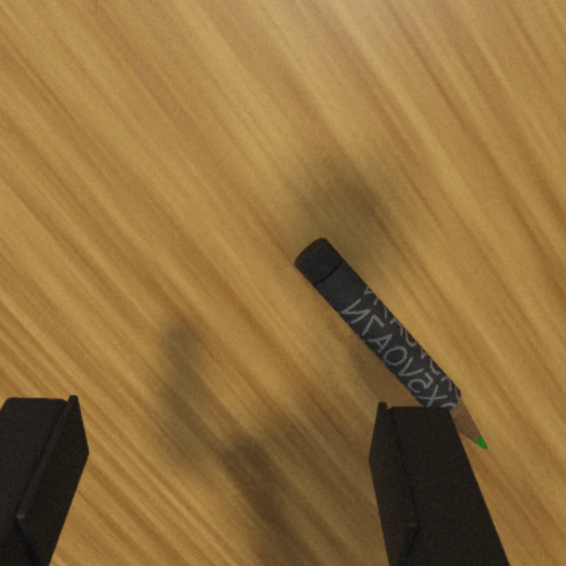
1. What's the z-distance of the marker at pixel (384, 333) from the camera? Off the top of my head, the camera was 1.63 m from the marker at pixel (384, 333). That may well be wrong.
0.2 m
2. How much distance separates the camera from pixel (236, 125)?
0.19 m
